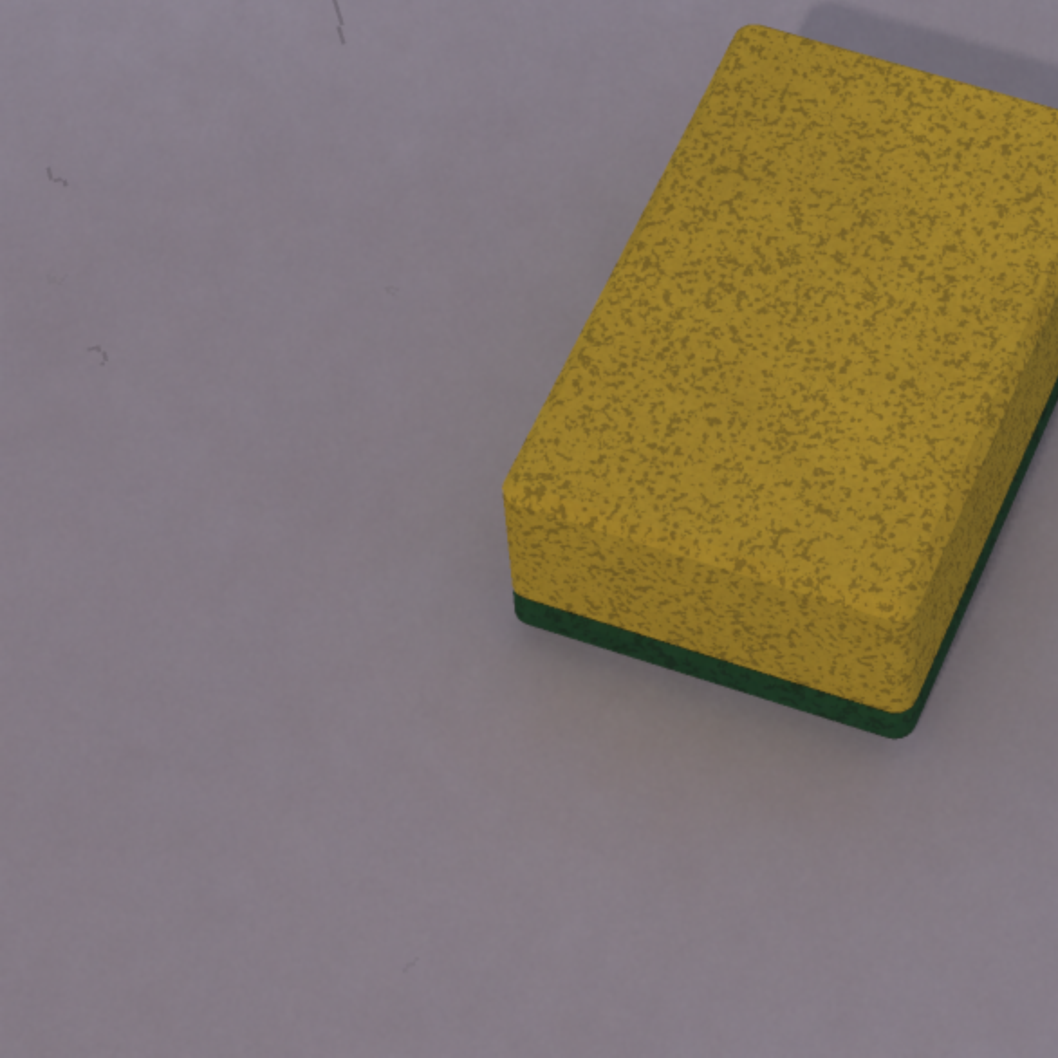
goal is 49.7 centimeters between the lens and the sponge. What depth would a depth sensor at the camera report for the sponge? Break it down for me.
Physical size ≈ 10.0 cm
Edges: (679, 673), (939, 77)
Size in pixels = √((939 - 679)² + (673 - 77)²) = 650 px
Focal length ≈ 4690 px
Distance from the camera = focal length × physical size / size in pixels = 4690 × 10.0 / 650 = 72.2 cm
